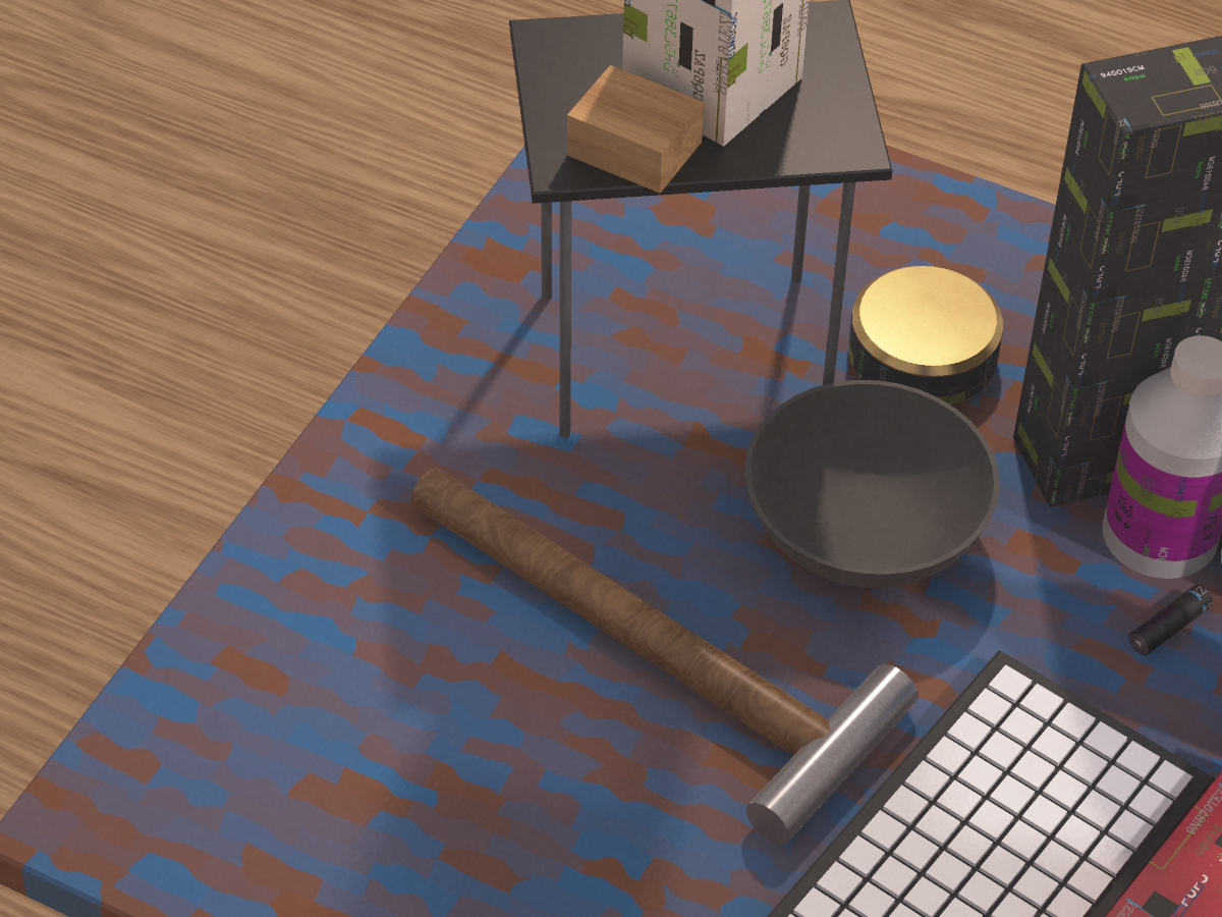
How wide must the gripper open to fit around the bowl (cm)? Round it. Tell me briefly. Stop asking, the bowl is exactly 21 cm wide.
21 cm

